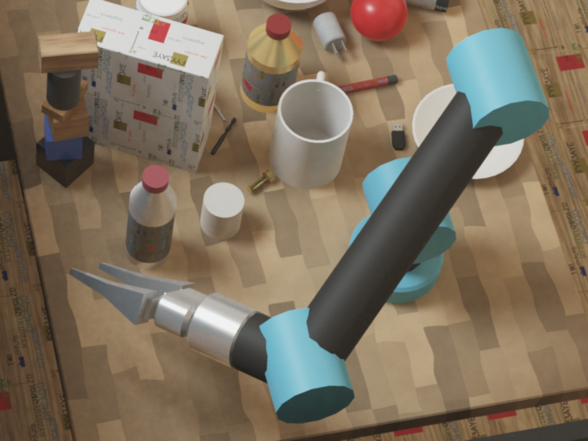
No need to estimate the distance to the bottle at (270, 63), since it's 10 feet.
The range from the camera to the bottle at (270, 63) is 10 feet.
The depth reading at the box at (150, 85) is 9.6 feet.
